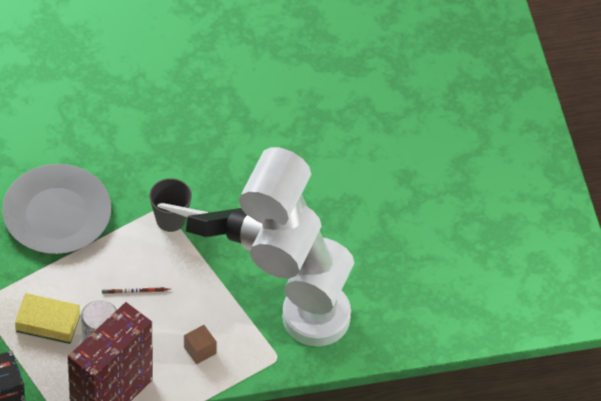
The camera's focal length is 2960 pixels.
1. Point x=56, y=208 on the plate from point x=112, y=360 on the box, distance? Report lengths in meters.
0.49
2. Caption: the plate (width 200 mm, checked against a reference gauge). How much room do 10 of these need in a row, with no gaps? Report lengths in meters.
2
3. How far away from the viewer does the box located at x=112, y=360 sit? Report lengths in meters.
5.08
